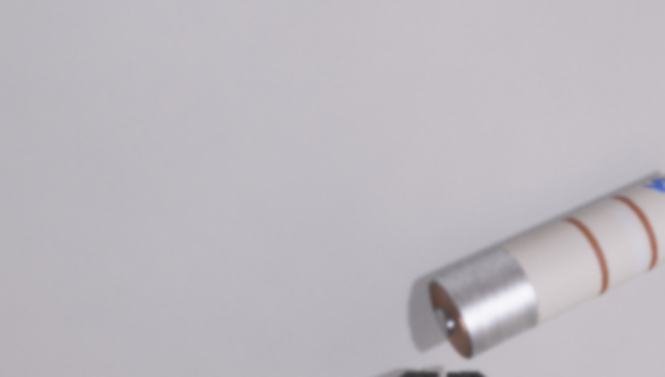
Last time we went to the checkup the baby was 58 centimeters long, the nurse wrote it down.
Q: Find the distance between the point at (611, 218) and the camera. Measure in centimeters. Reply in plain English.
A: Close to 12.2cm.
